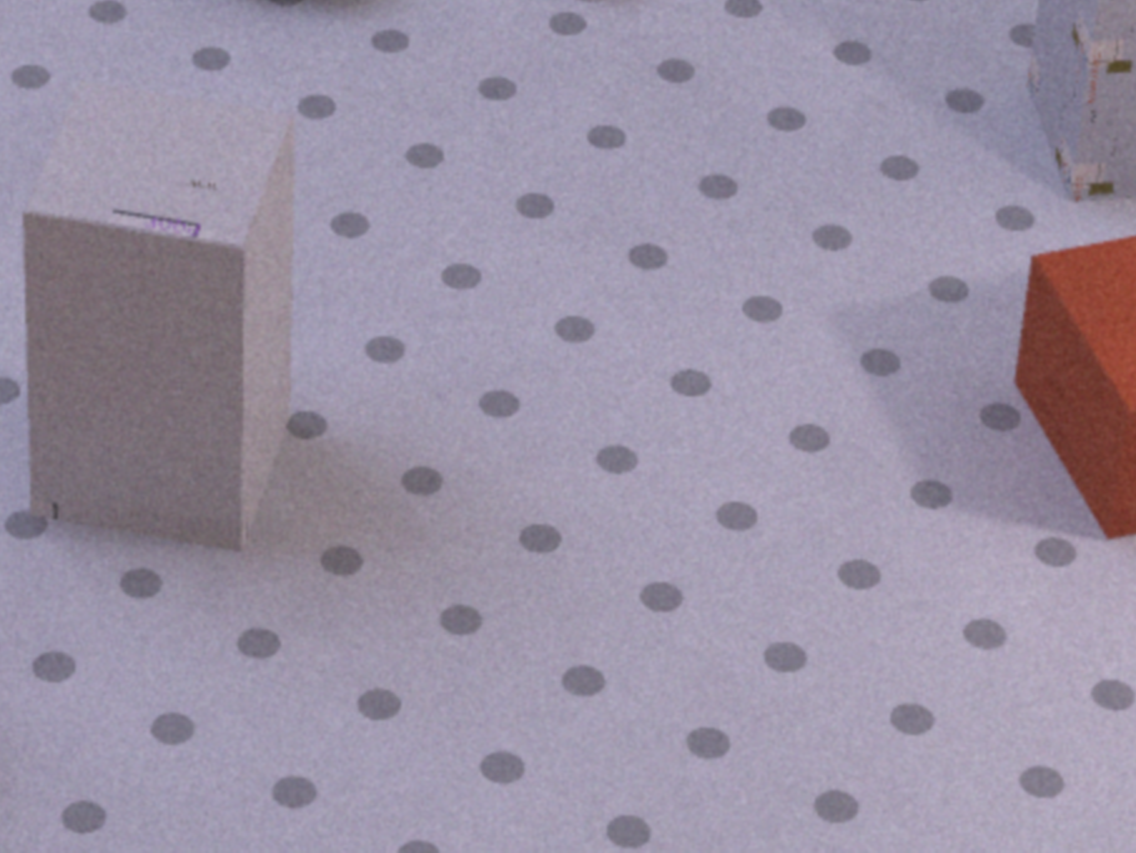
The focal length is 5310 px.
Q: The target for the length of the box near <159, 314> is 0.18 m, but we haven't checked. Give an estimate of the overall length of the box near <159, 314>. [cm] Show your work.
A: Distance from the camera: about 163.8 cm
Opposite edges: (152, 536), (161, 94)
Apparent size = sqrt((161 - 152)^2 + (536 - 94)^2) = 442 px
True size = distance from the camera * apparent size / focal length = 163.8 * 442 / 5310 = 13.6 cm
